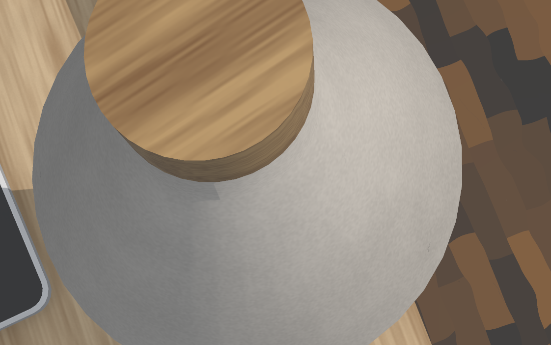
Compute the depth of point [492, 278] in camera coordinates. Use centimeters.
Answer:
~115 centimeters.
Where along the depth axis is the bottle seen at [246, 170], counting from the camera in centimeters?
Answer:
~14.6 centimeters.
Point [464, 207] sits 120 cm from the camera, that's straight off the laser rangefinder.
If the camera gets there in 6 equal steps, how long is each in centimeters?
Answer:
20 centimeters.
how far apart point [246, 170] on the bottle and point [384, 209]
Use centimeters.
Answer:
~4.6 centimeters.
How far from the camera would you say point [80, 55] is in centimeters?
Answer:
~21.2 centimeters.
